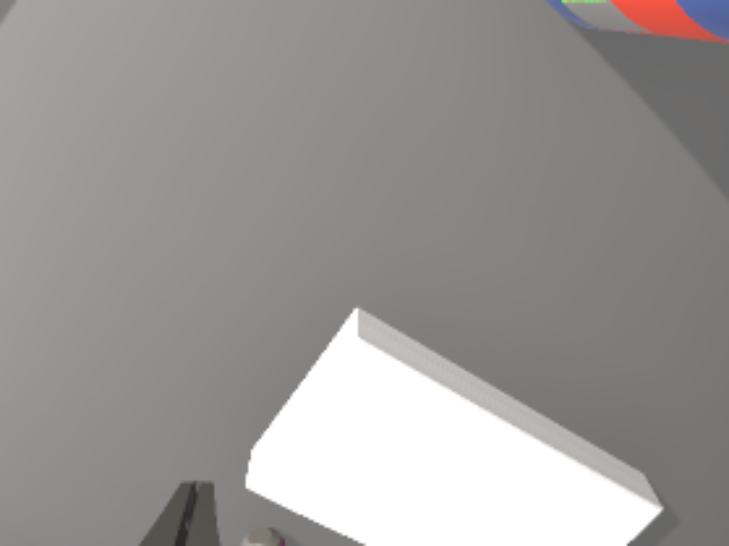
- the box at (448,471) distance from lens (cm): 23.2
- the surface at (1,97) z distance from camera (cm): 20.2
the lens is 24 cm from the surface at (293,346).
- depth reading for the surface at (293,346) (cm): 24
